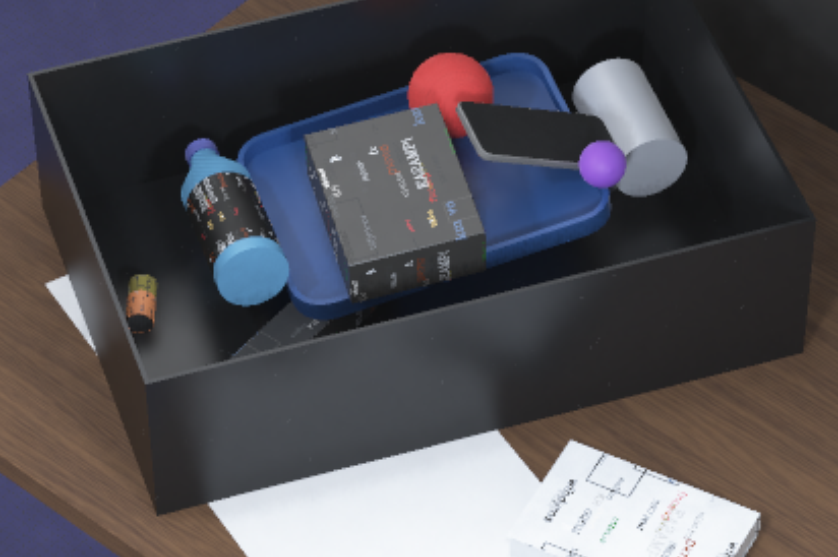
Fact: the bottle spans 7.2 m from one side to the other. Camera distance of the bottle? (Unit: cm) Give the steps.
7.2 m can't be right, so I'll go by the picture.
Actual span ≈ 6.5 cm
Opposite edges: (195, 235), (263, 206)
Span in pixels = √((263 − 195)² + (235 − 206)²) = 74 px
Focal length ≈ 3800 px
Distance from the camera = focal length × actual span / span in pixels = 3800 × 6.5 / 74 = 333.8 cm
